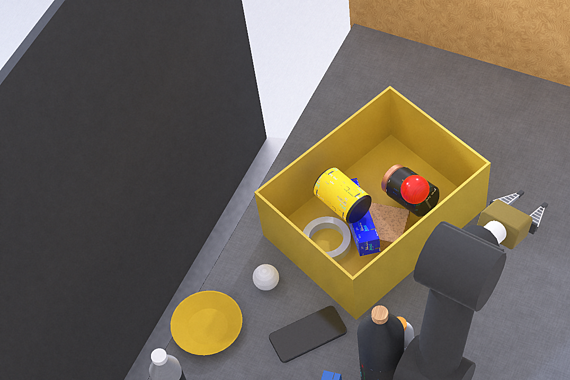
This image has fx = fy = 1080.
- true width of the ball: 0.06 m.
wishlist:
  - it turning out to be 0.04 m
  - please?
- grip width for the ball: 0.06 m.
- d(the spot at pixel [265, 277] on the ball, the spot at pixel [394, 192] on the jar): 0.33 m.
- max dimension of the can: 0.13 m.
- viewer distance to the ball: 2.3 m.
